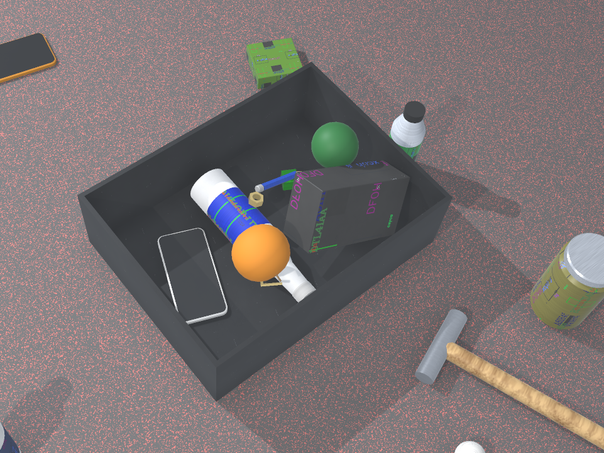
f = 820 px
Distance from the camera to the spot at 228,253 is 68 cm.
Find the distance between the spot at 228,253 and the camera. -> 68 cm.
